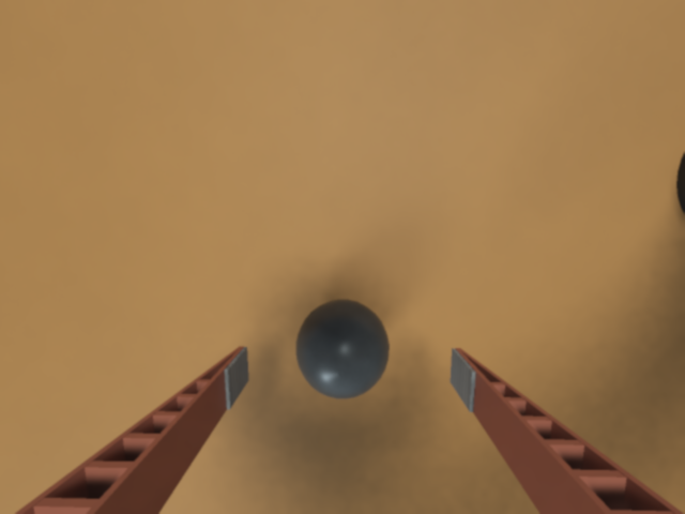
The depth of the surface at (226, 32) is 159mm.
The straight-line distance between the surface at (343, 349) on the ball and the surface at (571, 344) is 172mm.
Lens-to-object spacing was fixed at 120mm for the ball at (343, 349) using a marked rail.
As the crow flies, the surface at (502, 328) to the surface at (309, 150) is 173mm.
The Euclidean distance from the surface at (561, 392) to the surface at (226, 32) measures 319mm.
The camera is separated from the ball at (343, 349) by 120mm.
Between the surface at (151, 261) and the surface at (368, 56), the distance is 192mm.
